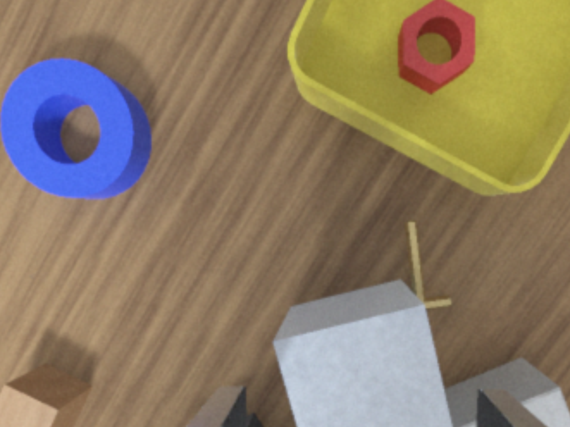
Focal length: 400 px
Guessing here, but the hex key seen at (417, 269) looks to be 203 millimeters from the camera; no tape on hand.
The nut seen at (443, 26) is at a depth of 195 millimeters.
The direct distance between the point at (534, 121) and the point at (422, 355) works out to 134 millimeters.
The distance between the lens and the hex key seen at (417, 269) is 200 millimeters.
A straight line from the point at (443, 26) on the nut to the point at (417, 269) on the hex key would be 116 millimeters long.
